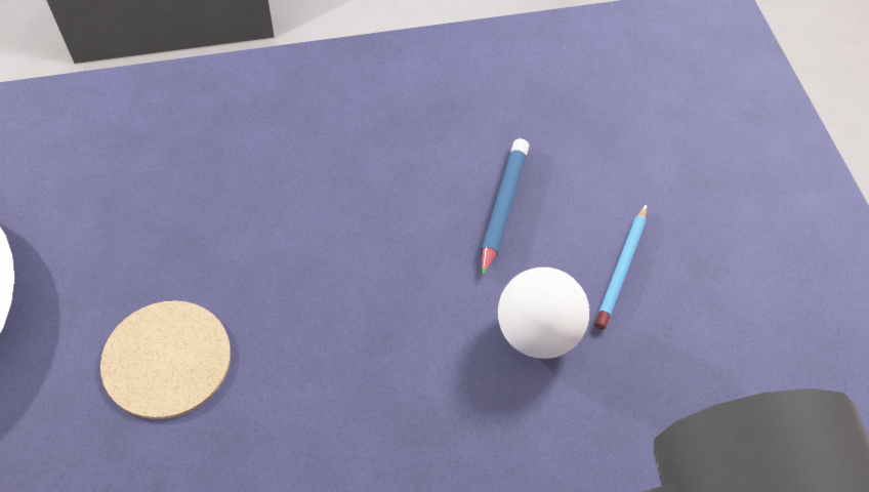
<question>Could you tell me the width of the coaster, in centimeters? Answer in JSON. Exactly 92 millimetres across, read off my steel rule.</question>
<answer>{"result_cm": 9.2}</answer>
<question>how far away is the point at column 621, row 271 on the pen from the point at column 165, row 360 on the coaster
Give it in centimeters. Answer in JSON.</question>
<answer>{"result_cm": 35.2}</answer>
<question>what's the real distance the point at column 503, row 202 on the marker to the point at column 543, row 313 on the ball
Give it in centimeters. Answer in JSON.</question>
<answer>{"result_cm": 13.7}</answer>
